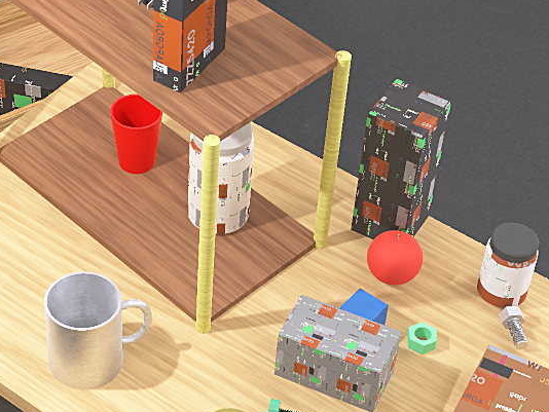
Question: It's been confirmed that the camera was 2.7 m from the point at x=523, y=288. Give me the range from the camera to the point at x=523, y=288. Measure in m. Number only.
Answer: 2.7

